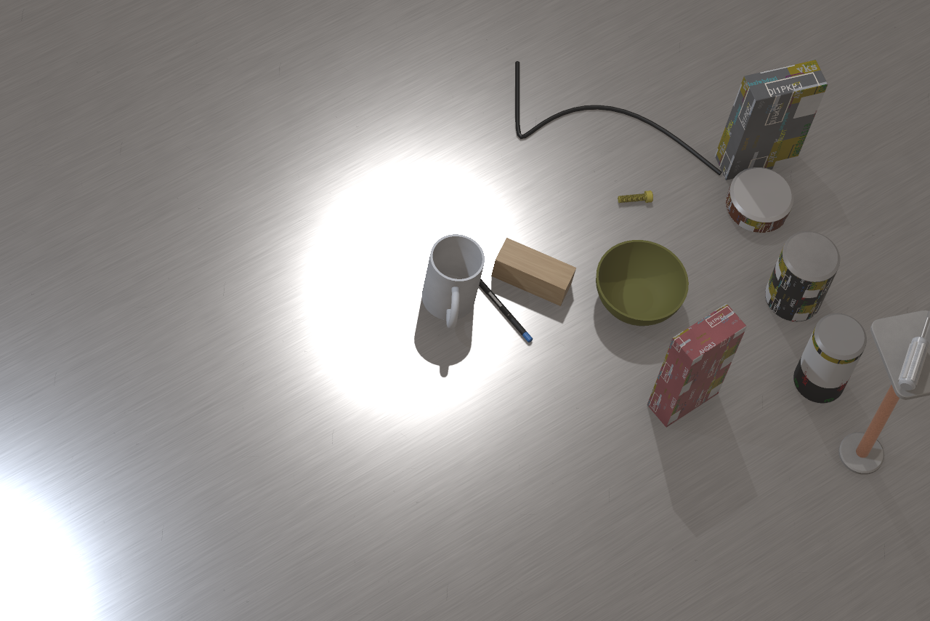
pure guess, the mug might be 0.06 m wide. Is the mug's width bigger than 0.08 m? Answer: No
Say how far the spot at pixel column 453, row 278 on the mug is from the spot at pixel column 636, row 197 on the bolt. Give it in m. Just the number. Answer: 0.28
